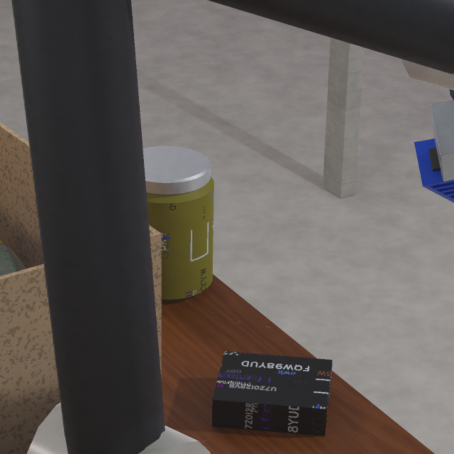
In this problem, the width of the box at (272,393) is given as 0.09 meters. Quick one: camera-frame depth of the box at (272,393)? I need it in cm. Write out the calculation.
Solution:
Real size = 9.0 cm (from the question)
Edge pixels: (215, 388), (329, 397)
Size in pixels = sqrt((329 - 215)^2 + (397 - 388)^2) = 114 px
Focal length ≈ 1540 px
Distance = focal length * real size / size in pixels = 1540 * 9.0 / 114 = 121.6 cm
